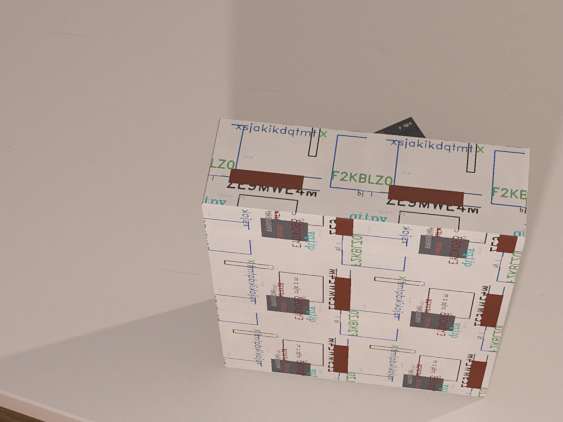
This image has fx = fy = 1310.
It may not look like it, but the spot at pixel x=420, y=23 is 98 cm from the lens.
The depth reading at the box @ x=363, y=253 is 69 cm.
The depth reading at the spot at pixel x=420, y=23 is 98 cm.
